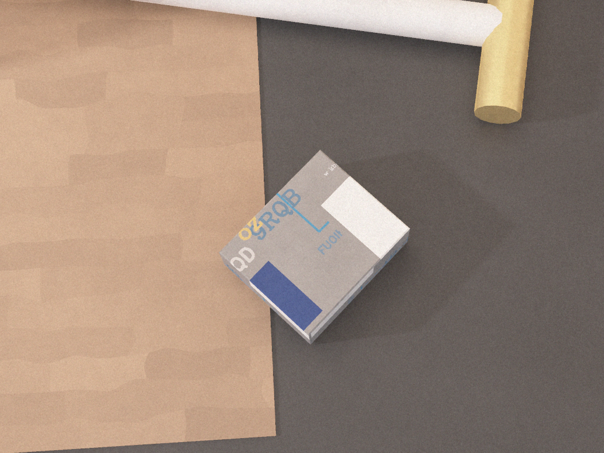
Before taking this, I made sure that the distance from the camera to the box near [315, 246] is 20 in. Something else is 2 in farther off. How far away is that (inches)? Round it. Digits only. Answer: 22
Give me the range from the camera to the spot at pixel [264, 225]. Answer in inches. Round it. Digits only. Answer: 20
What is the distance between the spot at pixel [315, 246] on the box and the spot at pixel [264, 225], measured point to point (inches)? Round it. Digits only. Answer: 1
